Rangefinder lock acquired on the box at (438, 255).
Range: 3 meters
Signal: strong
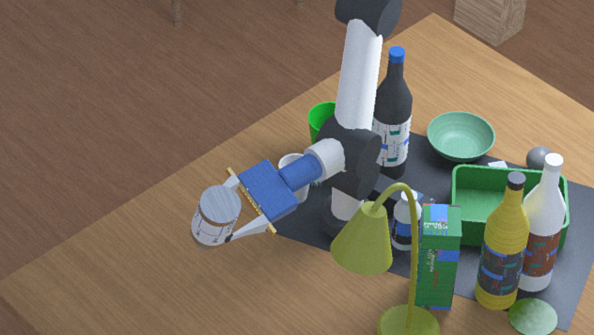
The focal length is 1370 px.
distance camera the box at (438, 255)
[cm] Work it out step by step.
Distance ~ 300.0 cm (your figure)
So the depth is 300.0 cm.
